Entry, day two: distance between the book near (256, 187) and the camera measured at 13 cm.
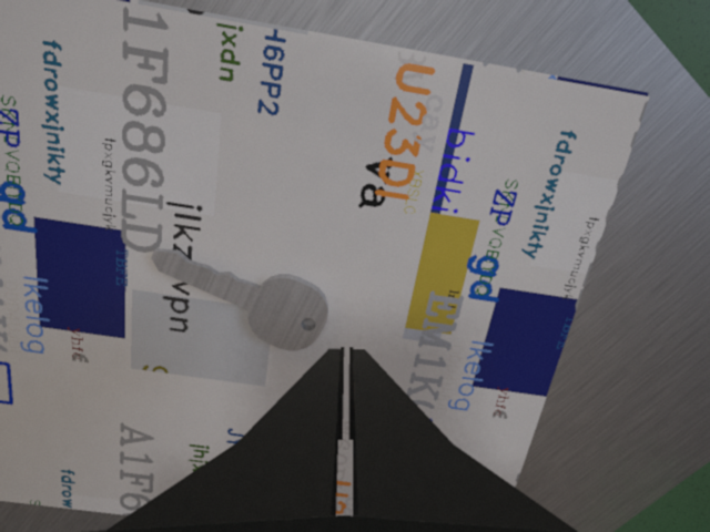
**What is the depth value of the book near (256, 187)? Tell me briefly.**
The depth is 13 cm.

